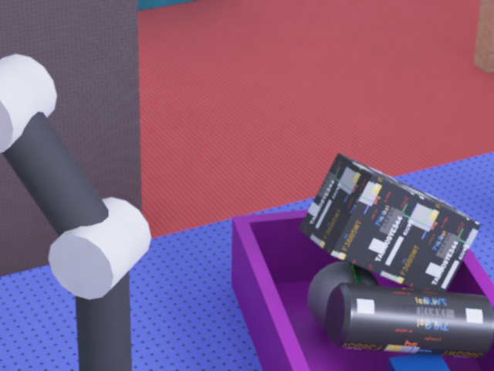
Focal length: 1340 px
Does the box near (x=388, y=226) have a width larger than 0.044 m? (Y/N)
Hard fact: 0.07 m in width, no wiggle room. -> Y
